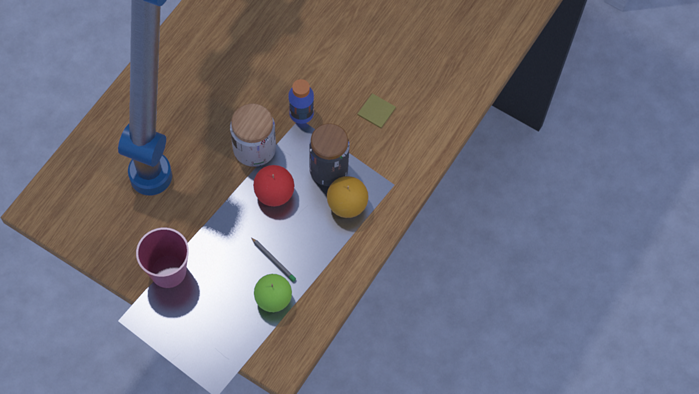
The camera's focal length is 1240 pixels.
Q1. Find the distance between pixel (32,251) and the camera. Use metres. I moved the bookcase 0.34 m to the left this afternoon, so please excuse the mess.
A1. 2.99 m, roughly.

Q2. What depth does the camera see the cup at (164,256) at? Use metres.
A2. Around 2.12 m.

